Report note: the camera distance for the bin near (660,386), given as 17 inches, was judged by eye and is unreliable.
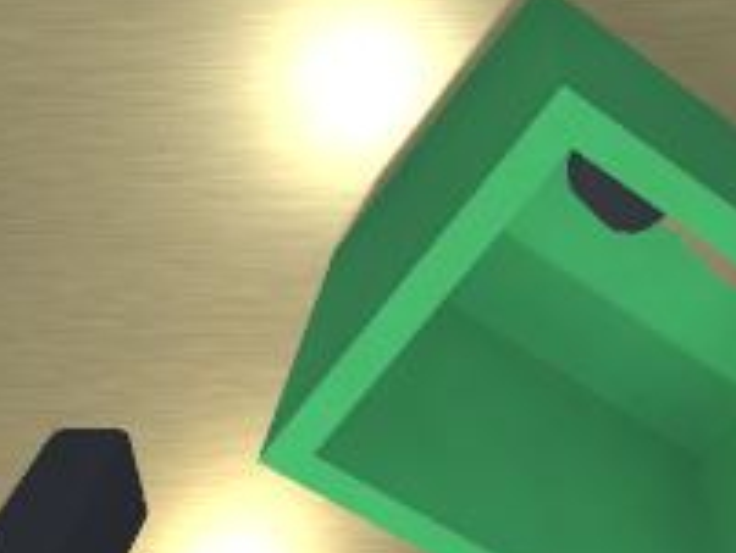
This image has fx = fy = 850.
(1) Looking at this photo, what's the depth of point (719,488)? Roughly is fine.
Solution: 8 inches.
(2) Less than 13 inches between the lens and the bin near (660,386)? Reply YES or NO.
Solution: YES.
